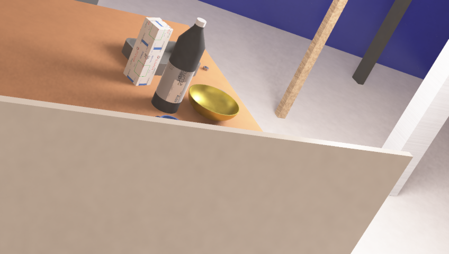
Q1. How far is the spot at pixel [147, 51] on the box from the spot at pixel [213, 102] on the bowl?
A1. Straight line: 0.3 m.

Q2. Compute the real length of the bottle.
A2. 0.32 m end to end.

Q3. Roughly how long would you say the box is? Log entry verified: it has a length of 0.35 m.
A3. 0.35 m.

